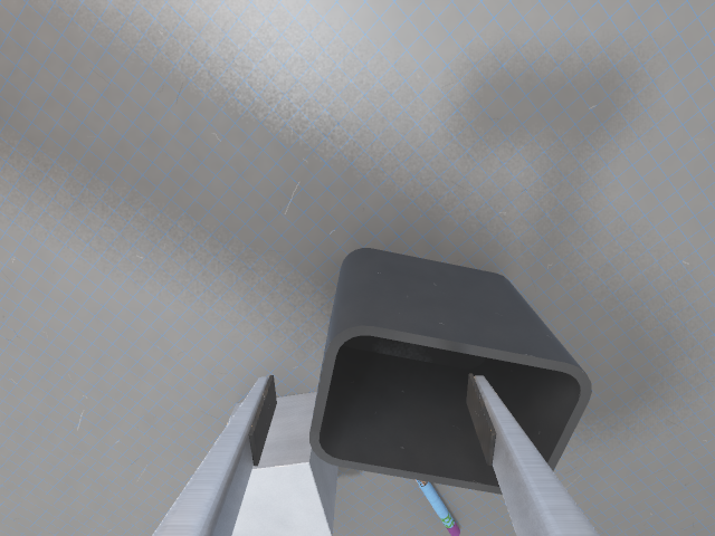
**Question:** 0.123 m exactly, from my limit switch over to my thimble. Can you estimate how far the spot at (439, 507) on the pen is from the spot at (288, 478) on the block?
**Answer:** 0.136 m.

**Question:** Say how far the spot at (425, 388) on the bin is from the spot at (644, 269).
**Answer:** 0.142 m.

